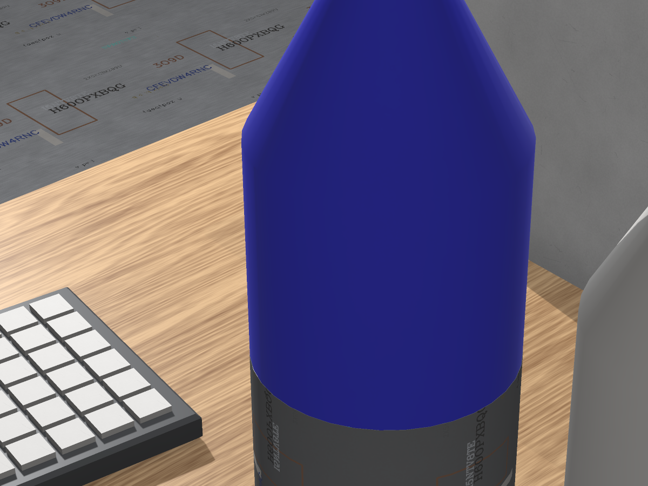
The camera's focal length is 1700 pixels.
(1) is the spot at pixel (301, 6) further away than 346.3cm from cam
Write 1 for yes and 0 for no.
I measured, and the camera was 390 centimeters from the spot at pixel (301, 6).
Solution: 1
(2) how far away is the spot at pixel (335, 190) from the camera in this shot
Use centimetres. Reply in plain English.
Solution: Depth: 55.7cm.
